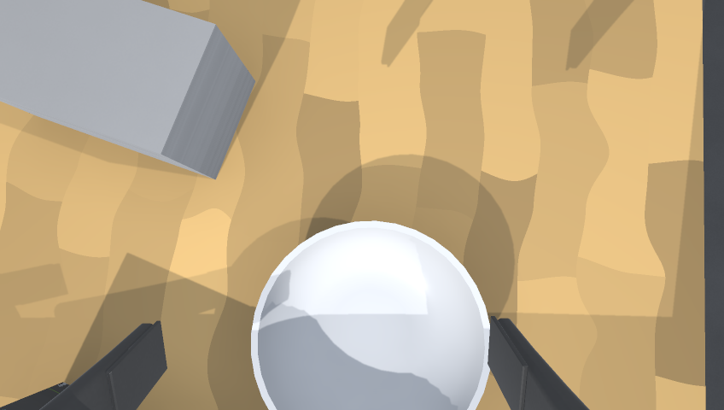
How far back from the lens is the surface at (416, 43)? 0.214 meters
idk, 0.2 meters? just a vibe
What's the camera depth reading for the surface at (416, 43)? 0.214 meters
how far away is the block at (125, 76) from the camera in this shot 0.16 meters
